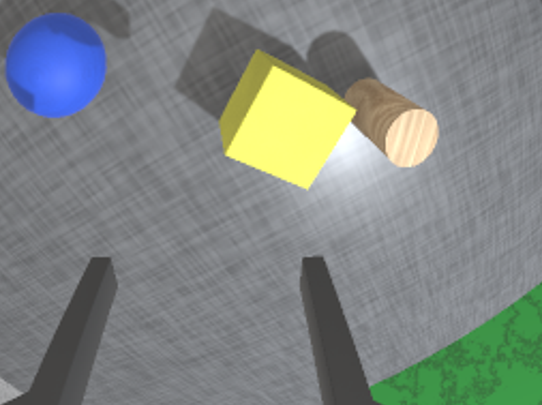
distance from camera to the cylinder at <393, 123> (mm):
183
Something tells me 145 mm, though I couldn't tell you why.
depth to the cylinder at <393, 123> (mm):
183
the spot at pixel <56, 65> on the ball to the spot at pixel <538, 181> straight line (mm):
417
